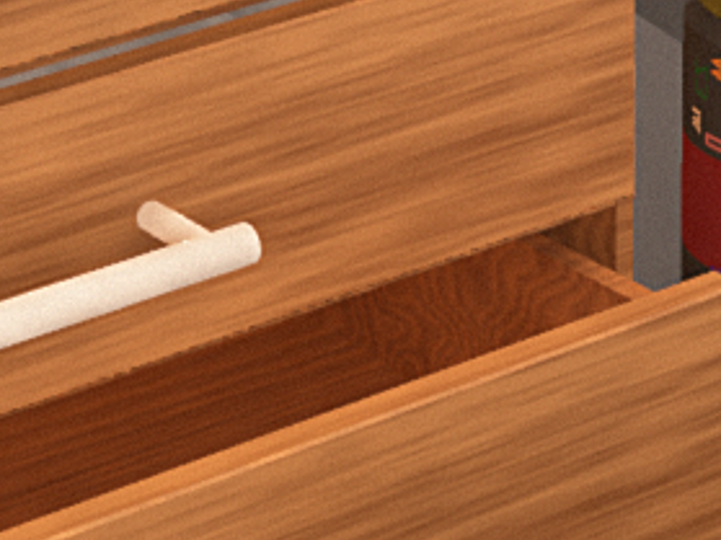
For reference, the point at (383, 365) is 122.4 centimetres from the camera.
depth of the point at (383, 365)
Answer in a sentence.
The depth is 122.4 centimetres.
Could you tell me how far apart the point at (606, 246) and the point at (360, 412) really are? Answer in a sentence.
It comes to 14.4 centimetres.
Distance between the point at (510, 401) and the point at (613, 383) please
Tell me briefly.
3.7 centimetres
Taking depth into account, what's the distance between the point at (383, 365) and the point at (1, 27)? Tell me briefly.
29.5 centimetres
